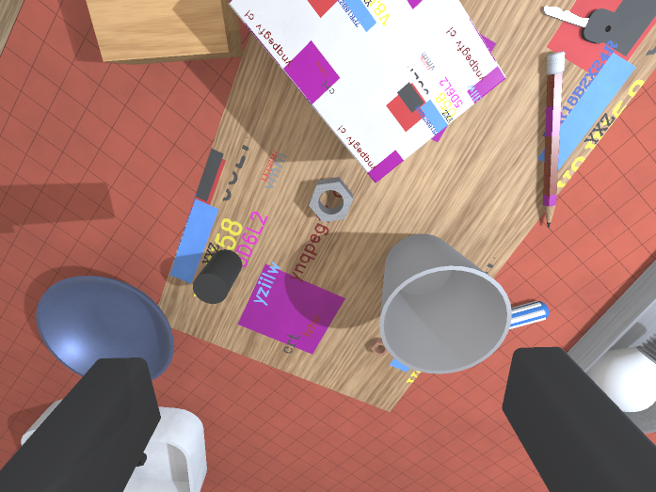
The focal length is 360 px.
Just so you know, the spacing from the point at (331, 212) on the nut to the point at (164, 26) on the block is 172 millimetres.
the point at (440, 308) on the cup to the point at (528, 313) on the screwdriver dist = 88 millimetres
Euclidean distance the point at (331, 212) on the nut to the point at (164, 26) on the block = 172 millimetres
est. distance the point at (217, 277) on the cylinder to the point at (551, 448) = 259 millimetres
